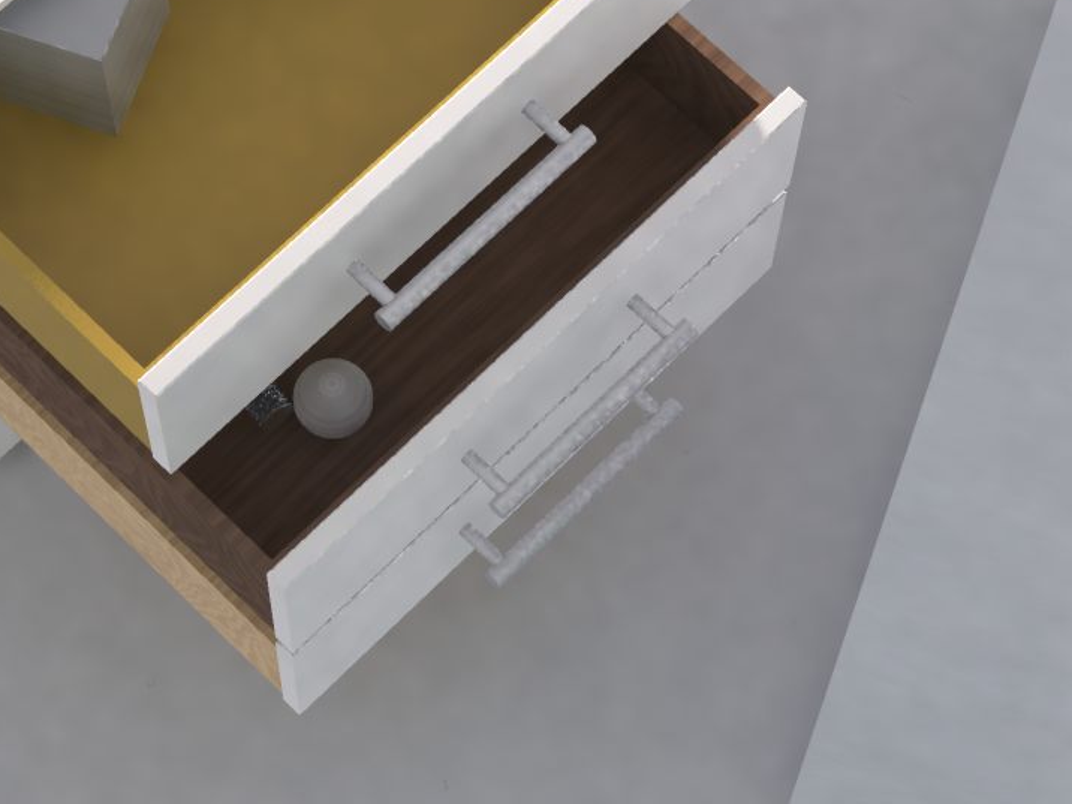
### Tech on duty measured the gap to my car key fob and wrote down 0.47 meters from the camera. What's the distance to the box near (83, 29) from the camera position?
1.71 meters

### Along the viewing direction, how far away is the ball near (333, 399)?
1.81 meters

